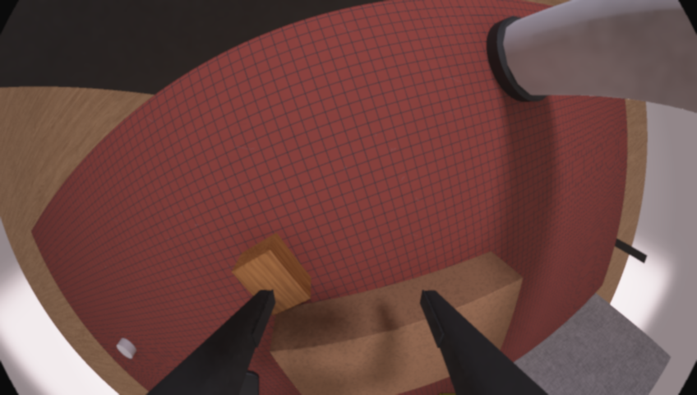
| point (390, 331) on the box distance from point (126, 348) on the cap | 412 mm |
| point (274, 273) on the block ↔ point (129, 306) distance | 258 mm |
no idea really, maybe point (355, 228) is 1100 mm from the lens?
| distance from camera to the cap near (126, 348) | 207 mm |
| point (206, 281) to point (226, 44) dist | 799 mm |
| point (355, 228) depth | 204 mm |
